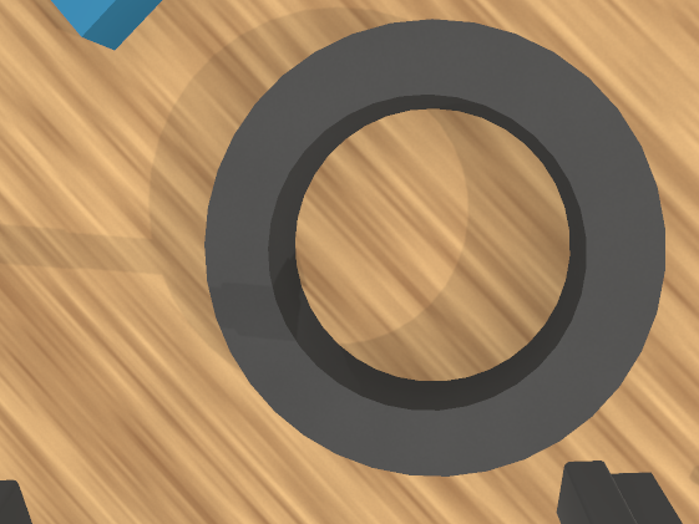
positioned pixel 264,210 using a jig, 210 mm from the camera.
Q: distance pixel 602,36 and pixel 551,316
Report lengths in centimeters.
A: ~10.2 centimetres
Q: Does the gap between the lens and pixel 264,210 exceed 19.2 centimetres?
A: Yes
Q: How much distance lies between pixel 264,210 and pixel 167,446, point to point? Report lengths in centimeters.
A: ~12.2 centimetres
